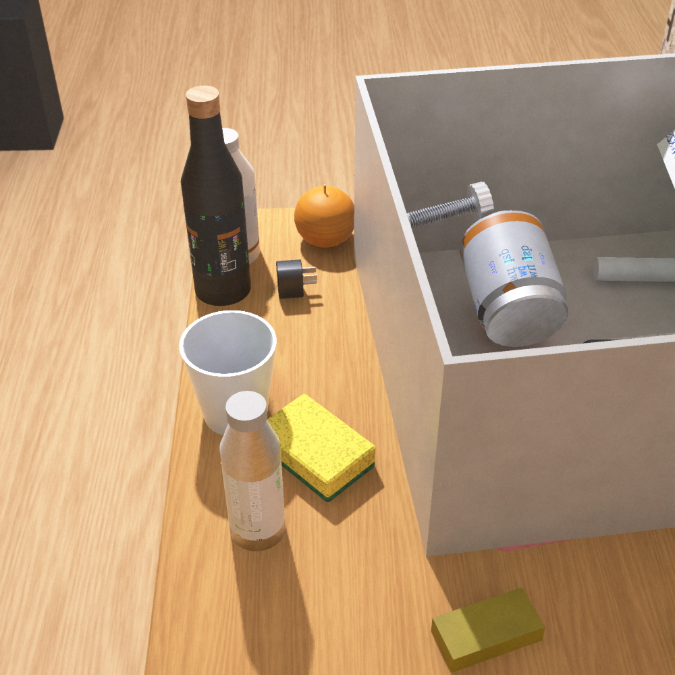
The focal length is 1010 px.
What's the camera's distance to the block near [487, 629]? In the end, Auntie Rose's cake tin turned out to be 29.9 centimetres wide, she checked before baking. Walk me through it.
True size ~ 4.1 cm
Opposite edges: (478, 602), (497, 655)
Size in the image = sqrt((497 - 478)**2 + (655 - 602)**2) = 56 px
Depth = focal length * true size / size in the image = 1010 * 4.1 / 56 = 73.9 cm
